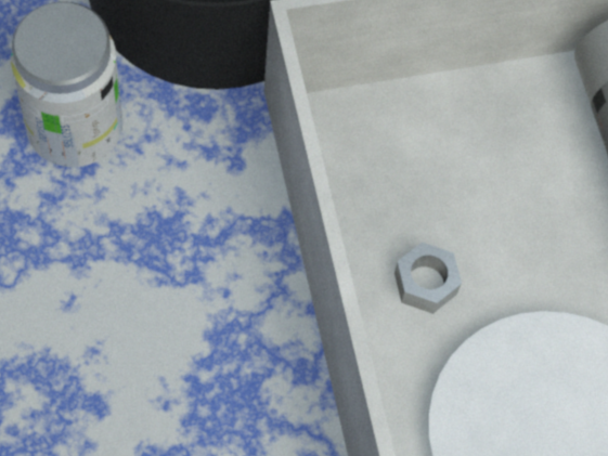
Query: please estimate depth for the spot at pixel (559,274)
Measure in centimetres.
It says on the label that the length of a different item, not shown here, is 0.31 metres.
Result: 101.5 centimeters
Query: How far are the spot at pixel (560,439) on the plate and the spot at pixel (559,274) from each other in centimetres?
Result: 11.6 centimeters
